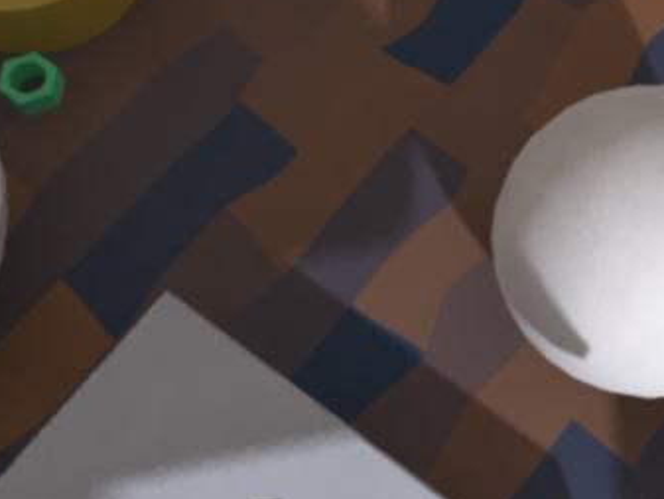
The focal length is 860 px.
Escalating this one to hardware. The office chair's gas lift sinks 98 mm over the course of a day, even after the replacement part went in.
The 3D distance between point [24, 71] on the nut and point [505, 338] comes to 138 mm.
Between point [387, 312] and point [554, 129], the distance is 64 mm.
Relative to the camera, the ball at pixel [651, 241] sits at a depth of 148 mm.
